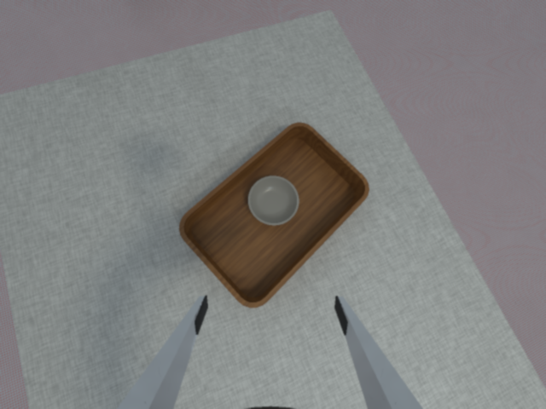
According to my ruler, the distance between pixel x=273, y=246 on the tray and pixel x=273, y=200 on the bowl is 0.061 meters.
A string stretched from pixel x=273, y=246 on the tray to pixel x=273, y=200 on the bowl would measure 0.061 meters.
